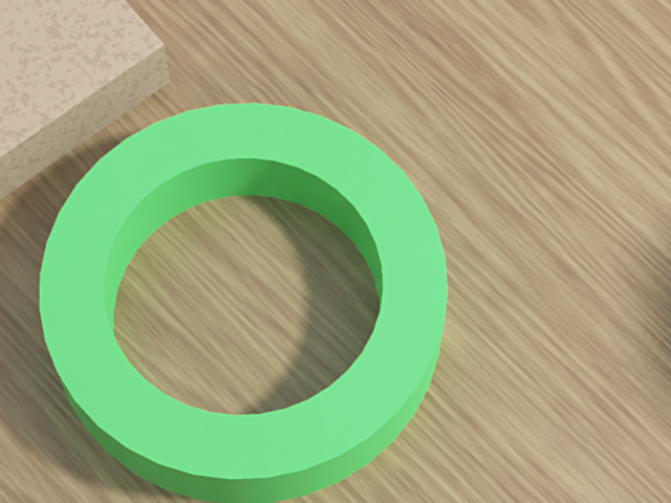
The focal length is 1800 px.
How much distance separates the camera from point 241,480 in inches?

18.5

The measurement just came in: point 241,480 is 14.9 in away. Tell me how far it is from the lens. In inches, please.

14.9

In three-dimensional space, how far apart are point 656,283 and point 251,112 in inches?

4

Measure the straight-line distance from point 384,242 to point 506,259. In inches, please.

1.4

